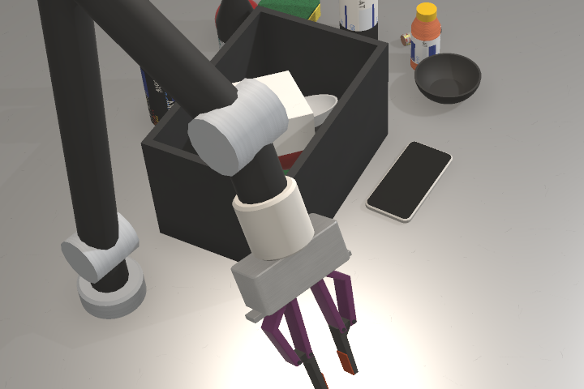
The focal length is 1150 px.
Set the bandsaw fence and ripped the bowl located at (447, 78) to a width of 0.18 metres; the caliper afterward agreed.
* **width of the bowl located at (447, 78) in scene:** 0.18 metres
